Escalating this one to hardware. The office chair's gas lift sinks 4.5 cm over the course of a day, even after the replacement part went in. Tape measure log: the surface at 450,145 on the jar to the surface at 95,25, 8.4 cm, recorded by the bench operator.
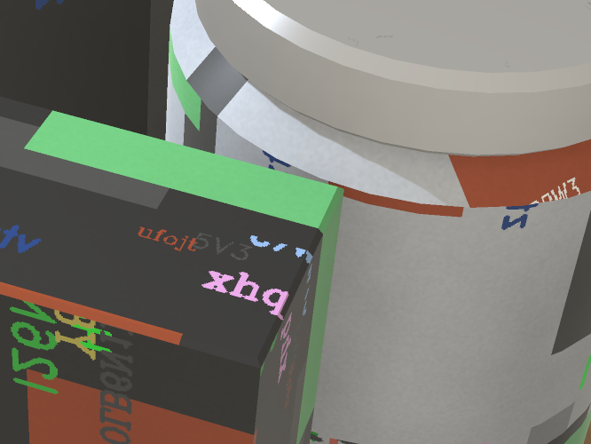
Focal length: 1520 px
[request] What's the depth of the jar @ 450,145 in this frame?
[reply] The depth is 18.2 cm.
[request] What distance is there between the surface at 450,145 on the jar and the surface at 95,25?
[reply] I get 8.4 cm.
